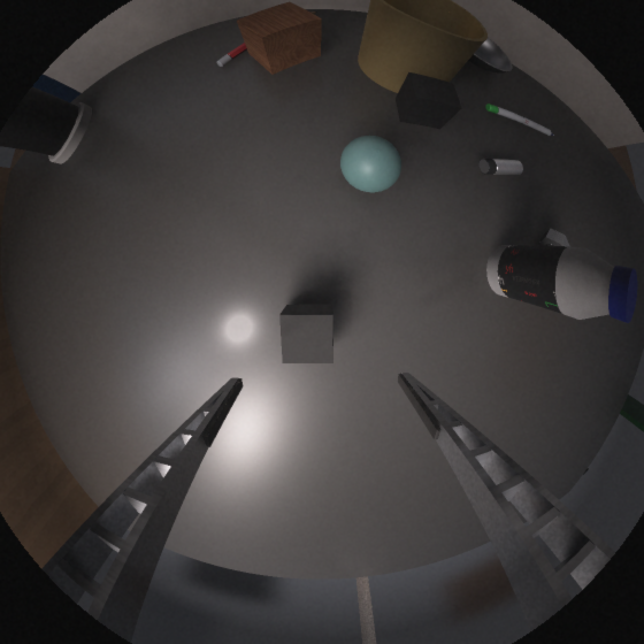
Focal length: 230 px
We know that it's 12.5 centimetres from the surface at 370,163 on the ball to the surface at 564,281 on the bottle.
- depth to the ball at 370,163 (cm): 10.1
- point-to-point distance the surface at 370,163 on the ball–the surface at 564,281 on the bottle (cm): 12.5
